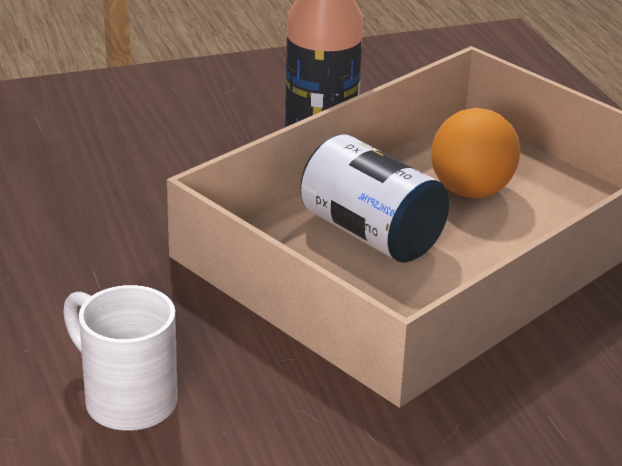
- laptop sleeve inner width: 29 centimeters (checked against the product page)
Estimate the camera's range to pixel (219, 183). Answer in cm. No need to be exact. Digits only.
113
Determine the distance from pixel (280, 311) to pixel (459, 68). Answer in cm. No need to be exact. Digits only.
38
